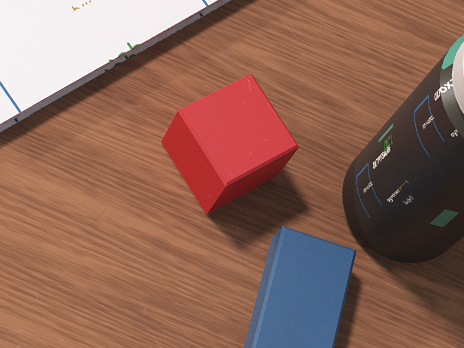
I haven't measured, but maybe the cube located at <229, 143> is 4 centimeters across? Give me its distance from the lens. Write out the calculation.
Actual size ≈ 5.3 cm
Endpoints: (180, 172), (277, 112)
Apparent size = √((277 − 180)² + (172 − 112)²) = 114 px
Focal length ≈ 1580 px
Distance from the camera = focal length × actual size / apparent size = 1580 × 5.3 / 114 = 73.5 cm
